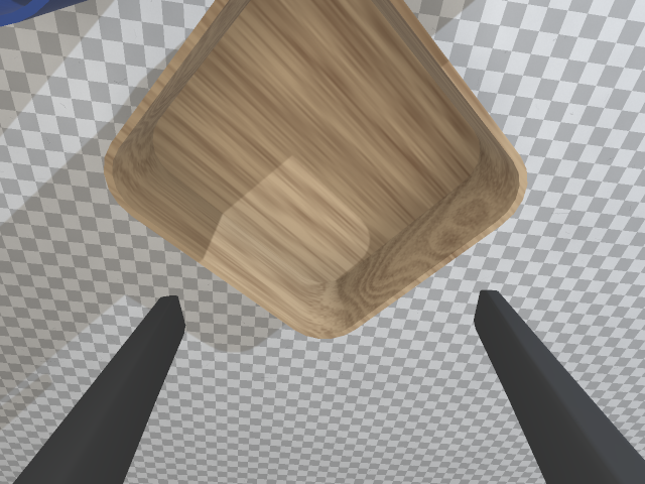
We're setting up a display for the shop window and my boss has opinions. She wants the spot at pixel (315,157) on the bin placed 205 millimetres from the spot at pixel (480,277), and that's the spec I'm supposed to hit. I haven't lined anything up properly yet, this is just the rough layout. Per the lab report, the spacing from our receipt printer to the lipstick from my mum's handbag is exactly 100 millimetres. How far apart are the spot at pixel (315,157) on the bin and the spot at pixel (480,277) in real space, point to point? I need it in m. I get 0.159 metres.
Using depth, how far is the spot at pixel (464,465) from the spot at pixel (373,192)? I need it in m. Estimated: 0.359 metres.
